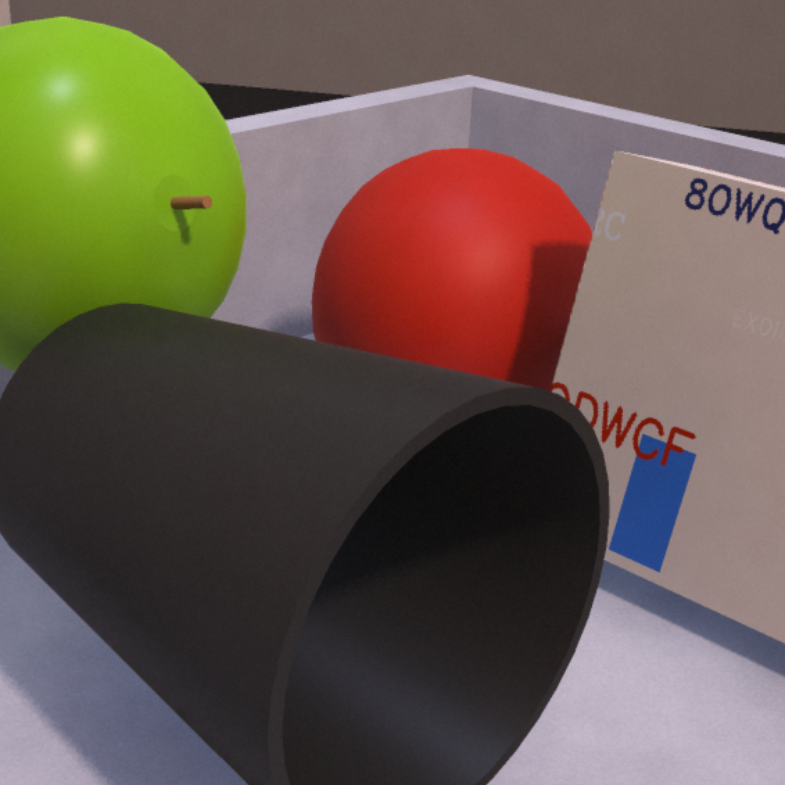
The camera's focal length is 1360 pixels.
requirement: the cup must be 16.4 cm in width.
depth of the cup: 20.9 cm
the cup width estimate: 7.7 cm
